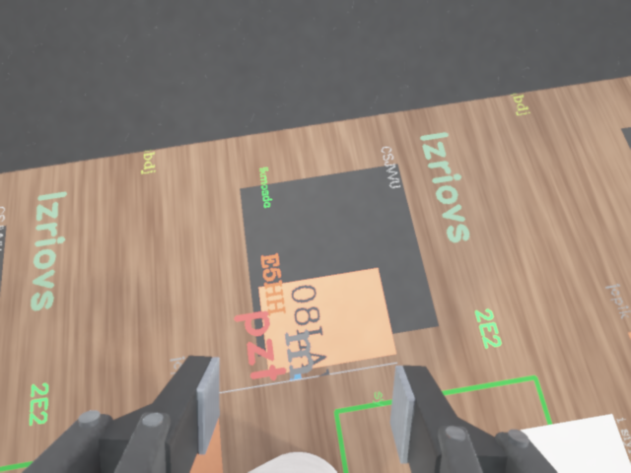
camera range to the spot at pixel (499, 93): 1203 millimetres
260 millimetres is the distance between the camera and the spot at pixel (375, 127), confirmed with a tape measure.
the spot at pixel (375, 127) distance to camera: 260 millimetres
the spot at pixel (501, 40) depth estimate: 1252 millimetres
